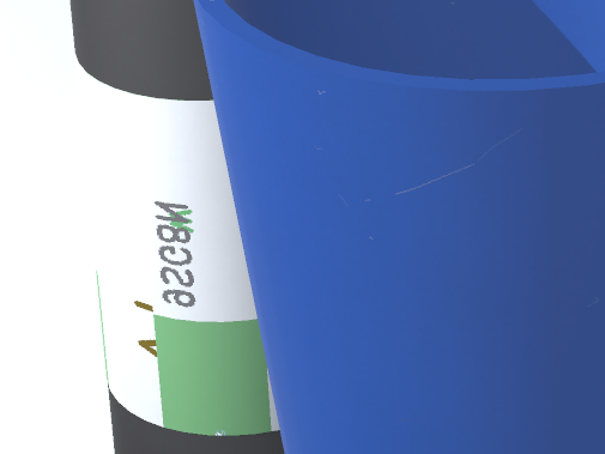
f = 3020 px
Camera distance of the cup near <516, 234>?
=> Its depth is about 360mm.
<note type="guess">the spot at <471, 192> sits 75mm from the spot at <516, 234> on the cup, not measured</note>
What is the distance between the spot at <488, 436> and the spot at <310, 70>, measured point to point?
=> Roughly 54mm.
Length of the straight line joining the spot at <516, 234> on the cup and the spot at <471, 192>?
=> It's about 8mm.
